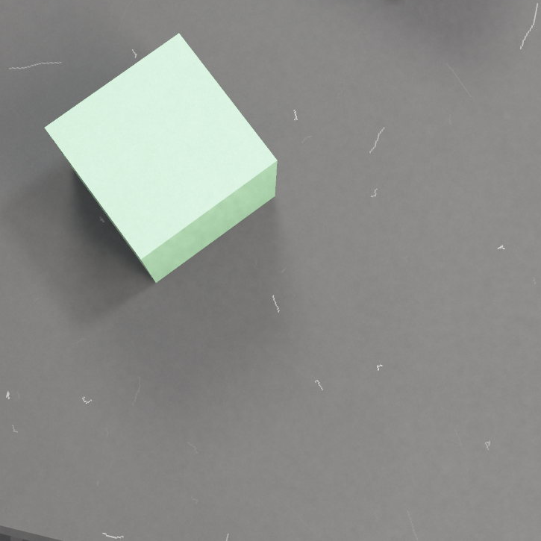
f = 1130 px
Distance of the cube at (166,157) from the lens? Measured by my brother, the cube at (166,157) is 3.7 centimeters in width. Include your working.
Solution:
True span ≈ 3.7 cm (as stated)
Opposite edges: (99, 205), (235, 106)
Span in the image = √((235 − 99)² + (205 − 106)²) = 168 px
Distance = focal length × true span ÷ span in the image = 1130 × 3.7 ÷ 168 = 24.9 cm
